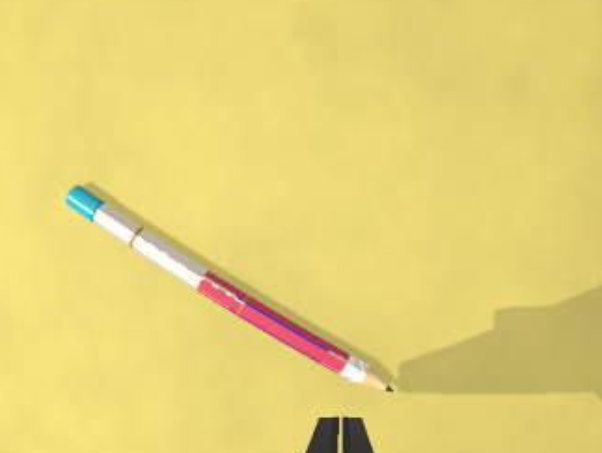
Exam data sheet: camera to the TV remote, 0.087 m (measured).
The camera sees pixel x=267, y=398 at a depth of 0.187 m.
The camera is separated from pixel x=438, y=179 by 0.176 m.
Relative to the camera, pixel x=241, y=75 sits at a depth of 0.177 m.
